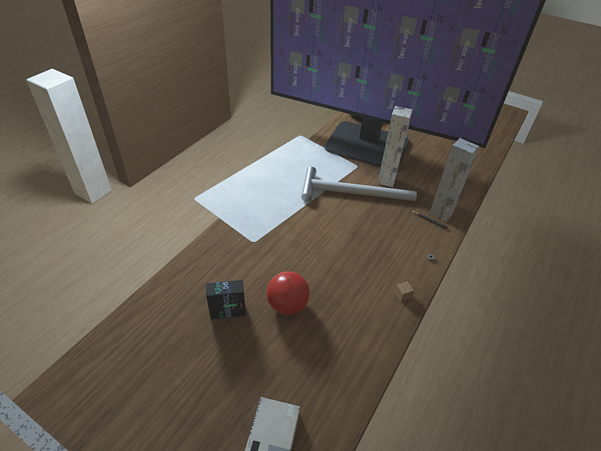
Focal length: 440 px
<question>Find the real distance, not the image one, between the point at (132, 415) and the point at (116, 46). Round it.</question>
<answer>1.63 meters.</answer>
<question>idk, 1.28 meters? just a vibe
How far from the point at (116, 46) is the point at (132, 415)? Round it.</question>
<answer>1.63 meters.</answer>
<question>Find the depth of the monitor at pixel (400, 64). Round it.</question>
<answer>1.09 meters.</answer>
